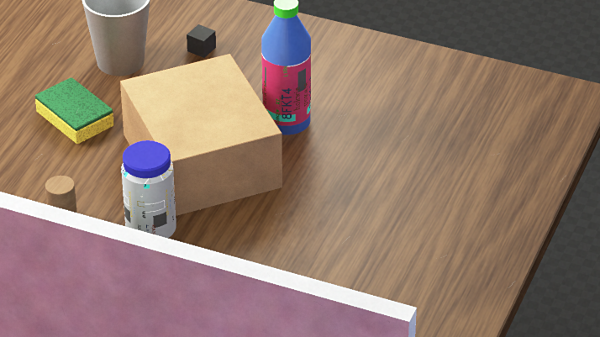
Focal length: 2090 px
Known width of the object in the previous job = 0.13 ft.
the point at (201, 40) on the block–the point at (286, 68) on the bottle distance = 0.7 ft
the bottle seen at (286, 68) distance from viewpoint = 8.6 ft
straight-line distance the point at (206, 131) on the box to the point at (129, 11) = 1 ft
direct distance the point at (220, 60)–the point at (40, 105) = 0.8 ft
